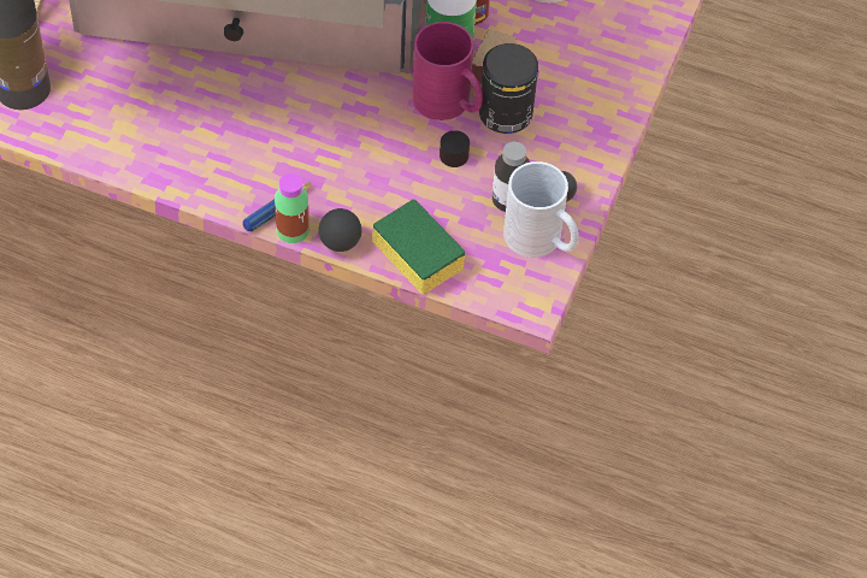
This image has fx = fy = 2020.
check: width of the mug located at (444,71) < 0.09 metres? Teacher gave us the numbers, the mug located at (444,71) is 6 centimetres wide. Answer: yes
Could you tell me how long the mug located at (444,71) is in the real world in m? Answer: 0.1
